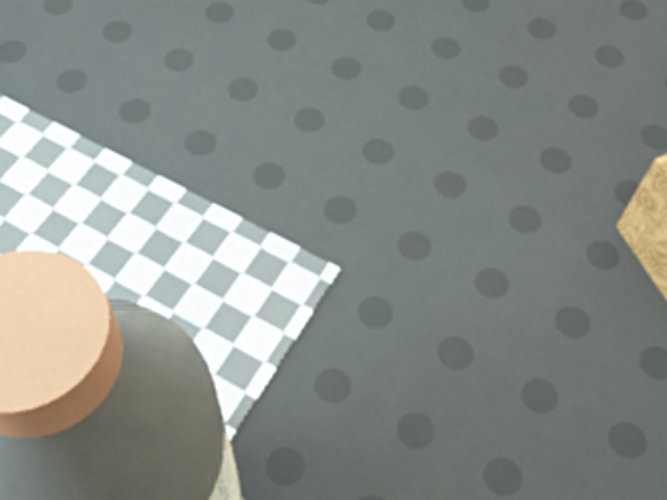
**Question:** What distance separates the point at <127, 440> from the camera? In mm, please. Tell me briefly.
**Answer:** Somewhere near 170 mm.

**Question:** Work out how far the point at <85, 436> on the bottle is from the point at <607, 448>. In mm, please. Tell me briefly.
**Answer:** 205 mm or so.

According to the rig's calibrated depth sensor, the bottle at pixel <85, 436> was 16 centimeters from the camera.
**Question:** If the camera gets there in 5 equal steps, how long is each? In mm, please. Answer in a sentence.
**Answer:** Going by the figure you gave, it's 32 mm.

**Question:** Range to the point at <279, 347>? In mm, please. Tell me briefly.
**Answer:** 316 mm.

